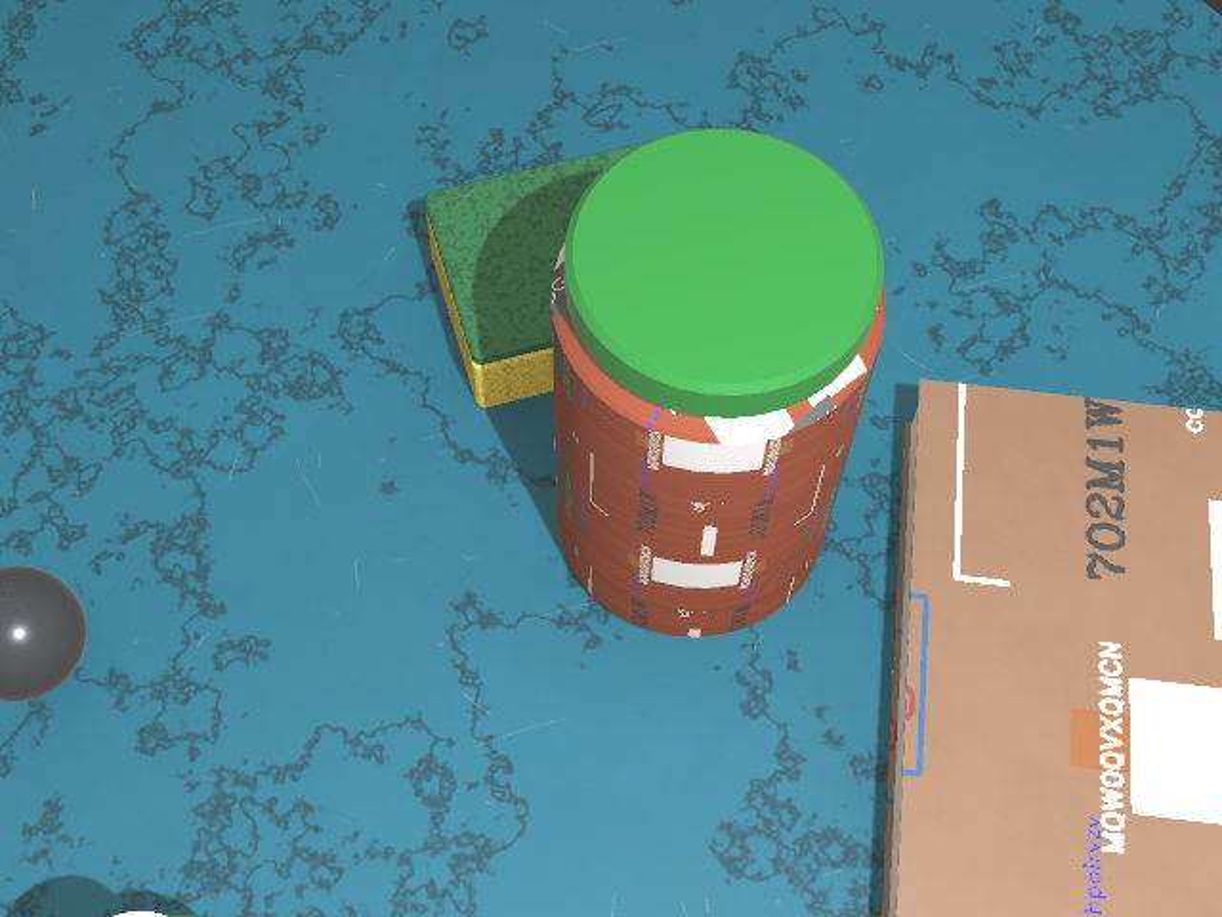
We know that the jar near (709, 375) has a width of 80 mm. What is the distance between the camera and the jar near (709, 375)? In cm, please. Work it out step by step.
Real span: about 8.0 cm, as given
Edge pixels: (554, 382), (869, 382)
Apparent span = 869 - 554 = 315 px
Focal length: about 1750 px
Depth = focal length * real span / apparent span = 1750 * 8.0 / 315 = 44.4 cm
